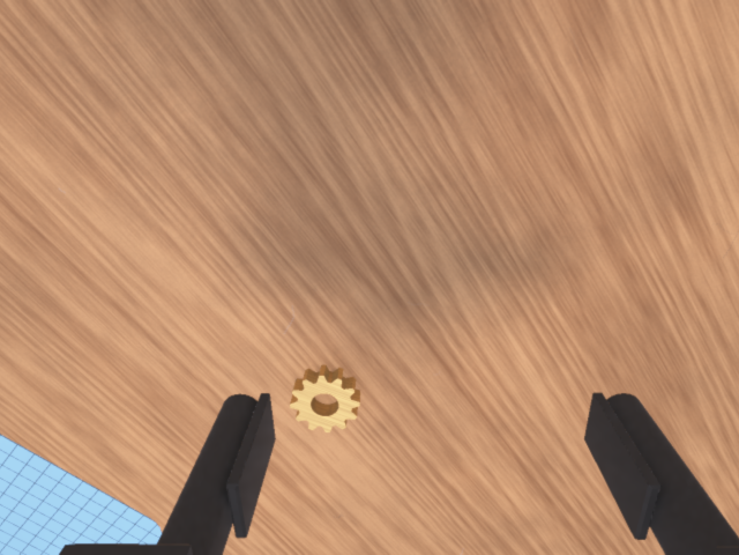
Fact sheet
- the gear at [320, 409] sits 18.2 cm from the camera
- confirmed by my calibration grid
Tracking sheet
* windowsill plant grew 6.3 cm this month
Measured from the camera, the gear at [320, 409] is 18.2 cm away.
